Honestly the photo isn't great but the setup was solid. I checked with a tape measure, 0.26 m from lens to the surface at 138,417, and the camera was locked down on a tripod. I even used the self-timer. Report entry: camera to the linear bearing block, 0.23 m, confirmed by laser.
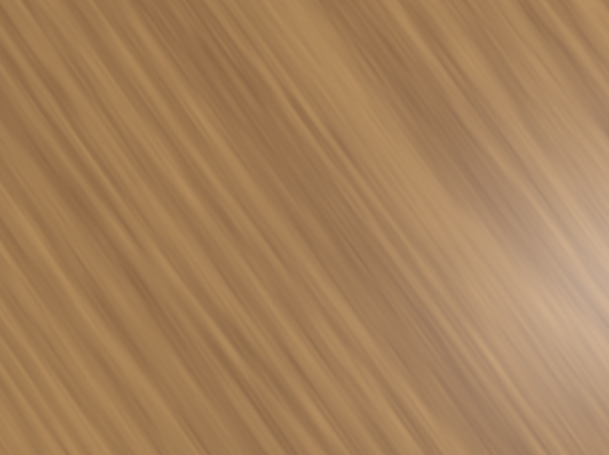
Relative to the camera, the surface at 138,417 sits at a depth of 0.26 m.
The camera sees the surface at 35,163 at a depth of 0.27 m.
